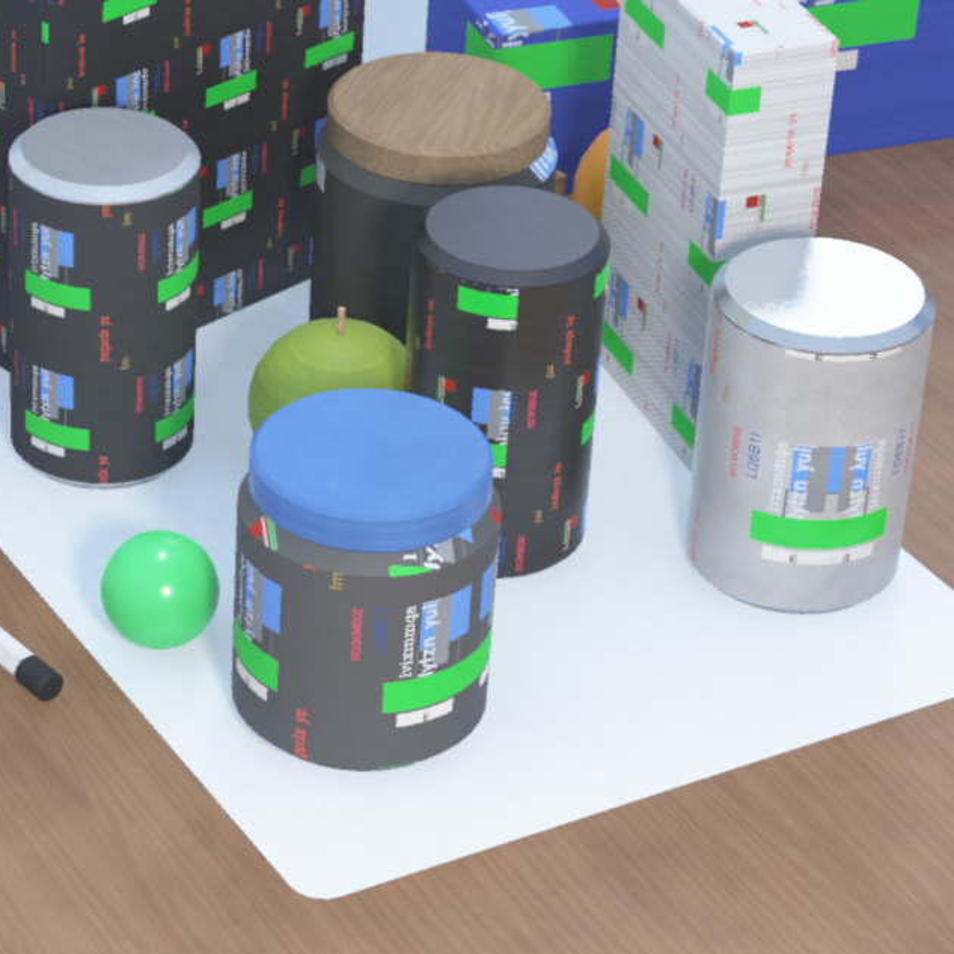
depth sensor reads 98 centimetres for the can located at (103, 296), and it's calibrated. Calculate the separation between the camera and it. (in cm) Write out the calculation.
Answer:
Depth ≈ 98.0 cm (from the question)
Answer: 98.0 cm
